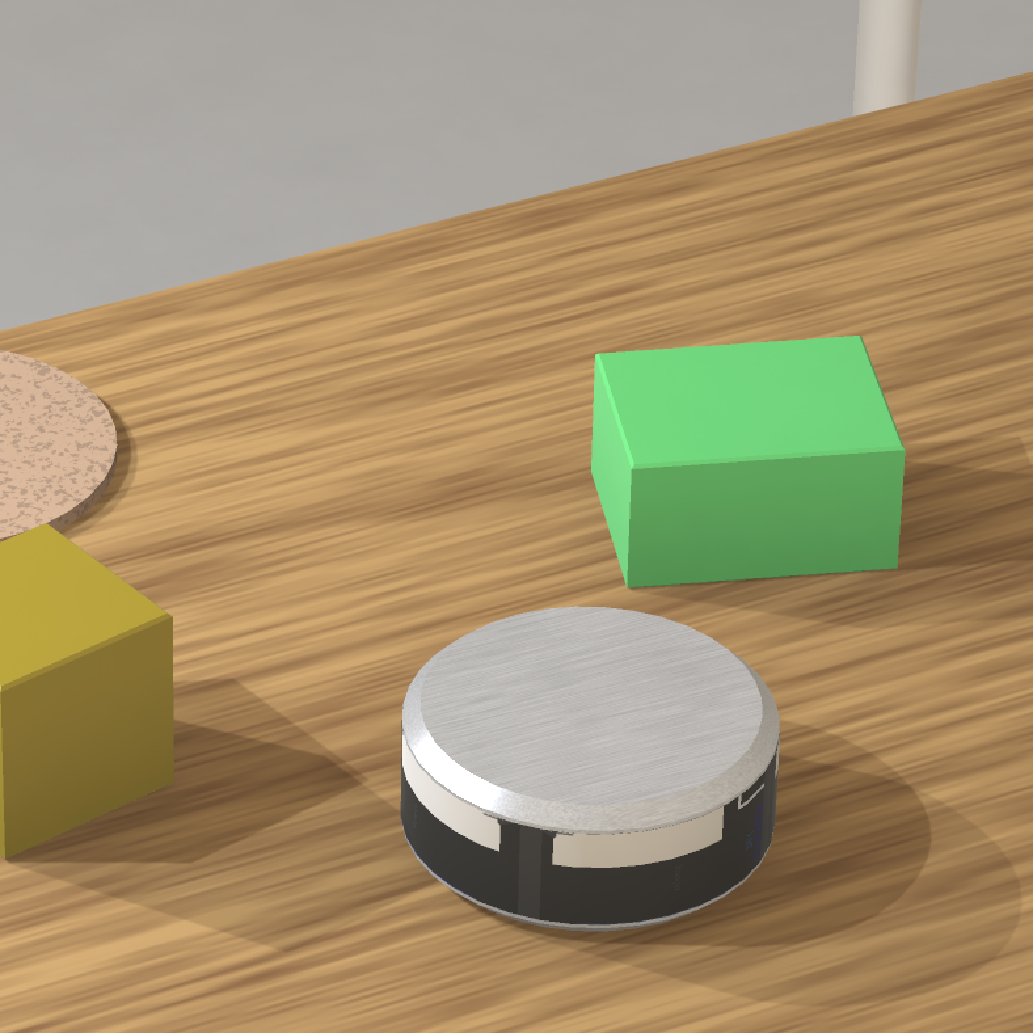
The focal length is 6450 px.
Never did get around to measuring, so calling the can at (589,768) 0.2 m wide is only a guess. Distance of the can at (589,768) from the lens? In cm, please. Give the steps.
True size ~ 8.4 cm
Edges: (401, 769), (778, 769)
Size in the image = 778 - 401 = 377 px
Depth = focal length * true size / size in the image = 6450 * 8.4 / 377 = 143.7 cm
